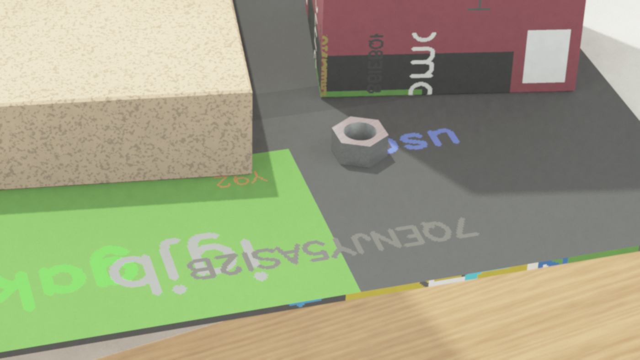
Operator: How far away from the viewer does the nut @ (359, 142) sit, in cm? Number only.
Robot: 56
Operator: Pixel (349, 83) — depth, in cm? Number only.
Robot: 59
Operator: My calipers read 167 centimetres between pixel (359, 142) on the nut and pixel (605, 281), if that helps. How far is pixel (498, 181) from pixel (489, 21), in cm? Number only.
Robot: 6
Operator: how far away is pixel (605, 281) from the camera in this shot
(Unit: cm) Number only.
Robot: 223
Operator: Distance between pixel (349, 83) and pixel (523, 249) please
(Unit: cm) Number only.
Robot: 11
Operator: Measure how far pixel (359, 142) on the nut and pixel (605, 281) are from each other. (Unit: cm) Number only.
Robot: 167
